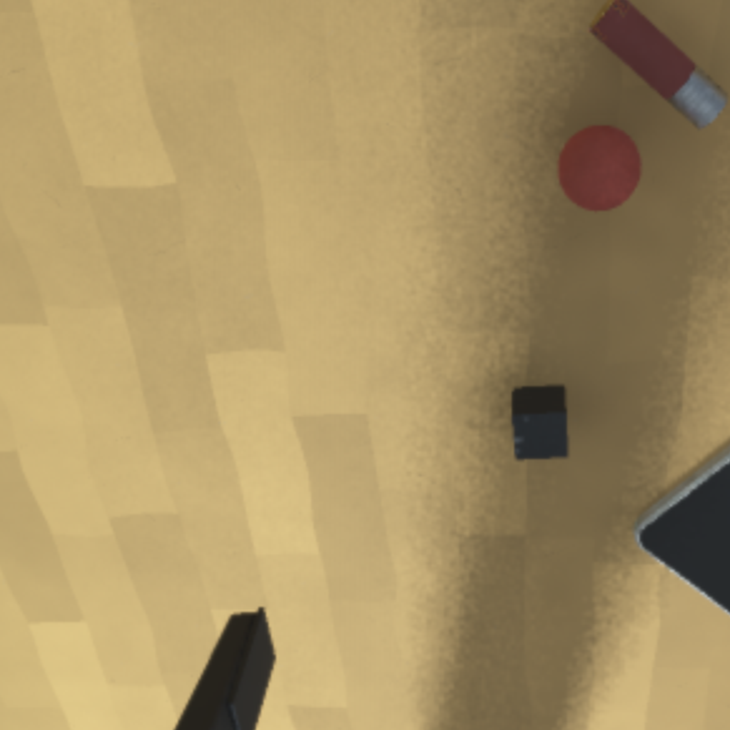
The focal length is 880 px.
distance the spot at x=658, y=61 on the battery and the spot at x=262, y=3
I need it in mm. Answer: 131 millimeters
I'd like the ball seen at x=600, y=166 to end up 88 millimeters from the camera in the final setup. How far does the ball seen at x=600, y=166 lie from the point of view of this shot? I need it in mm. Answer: 286 millimeters
